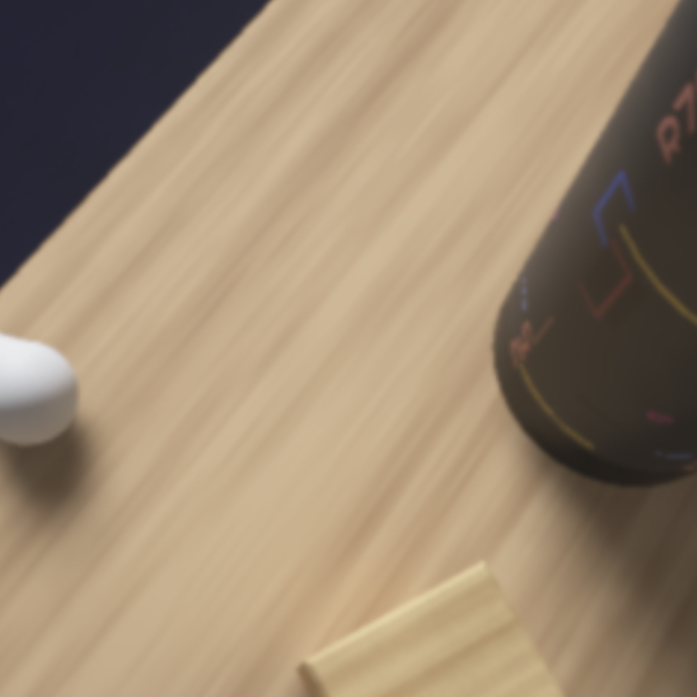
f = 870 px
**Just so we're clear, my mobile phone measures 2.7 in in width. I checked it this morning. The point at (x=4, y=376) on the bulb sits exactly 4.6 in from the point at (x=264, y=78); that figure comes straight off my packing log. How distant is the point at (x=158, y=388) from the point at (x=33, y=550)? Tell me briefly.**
Straight line: 1.9 in.

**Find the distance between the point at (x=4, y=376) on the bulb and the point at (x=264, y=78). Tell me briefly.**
4.6 in

